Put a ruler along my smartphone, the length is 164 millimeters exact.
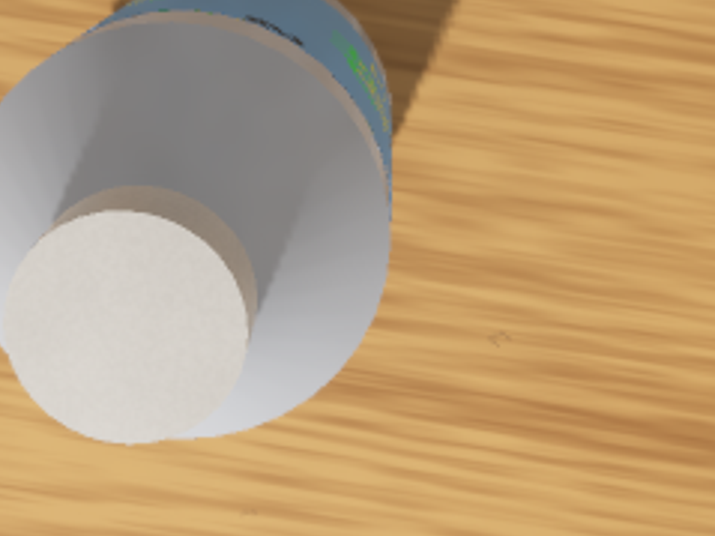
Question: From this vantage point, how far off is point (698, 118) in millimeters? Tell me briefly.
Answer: The depth is 311 millimeters.

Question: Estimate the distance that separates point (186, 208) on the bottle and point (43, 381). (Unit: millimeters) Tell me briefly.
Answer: They're about 28 millimeters apart.

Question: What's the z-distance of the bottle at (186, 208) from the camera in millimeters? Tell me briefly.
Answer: The camera is 185 millimeters from the bottle at (186, 208).

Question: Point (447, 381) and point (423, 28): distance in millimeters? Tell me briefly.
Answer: Roughly 78 millimeters in a straight line.

